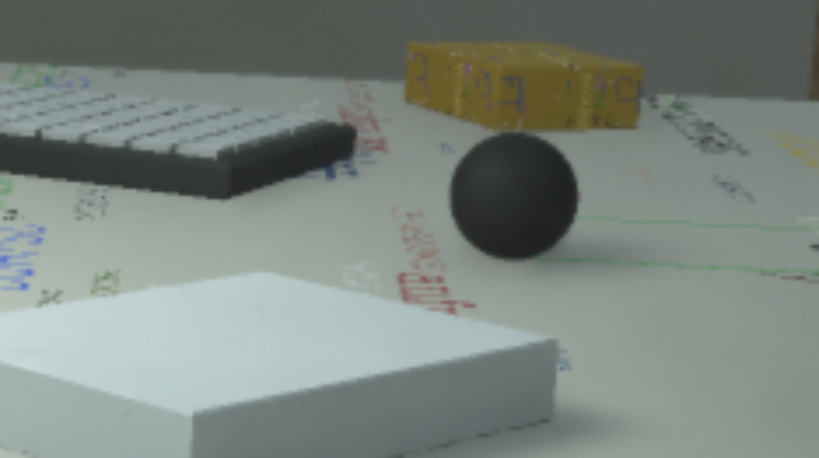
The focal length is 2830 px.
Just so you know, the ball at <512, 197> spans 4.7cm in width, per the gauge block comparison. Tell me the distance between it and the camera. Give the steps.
Actual size: about 4.7 cm (given)
Opposite edges: (449, 195), (575, 195)
Size in pixels = 575 - 449 = 126 px
Distance from the camera = focal length * actual size / size in pixels = 2830 * 4.7 / 126 = 105.6 cm
